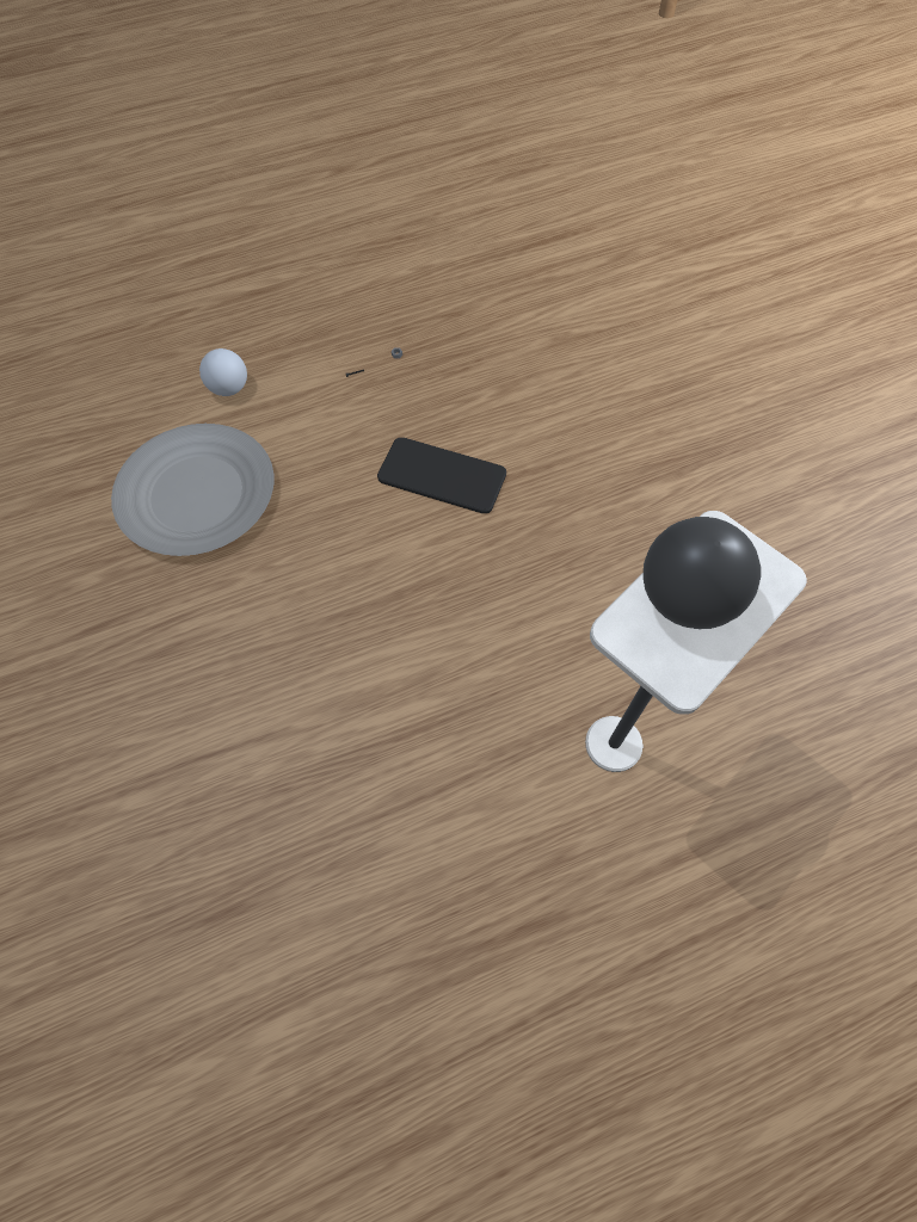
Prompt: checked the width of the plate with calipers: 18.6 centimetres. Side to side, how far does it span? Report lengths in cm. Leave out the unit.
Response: 18.6

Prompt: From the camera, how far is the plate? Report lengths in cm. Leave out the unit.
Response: 89.2

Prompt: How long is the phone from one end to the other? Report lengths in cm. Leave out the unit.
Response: 14.2

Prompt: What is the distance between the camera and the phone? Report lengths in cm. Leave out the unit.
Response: 89.4

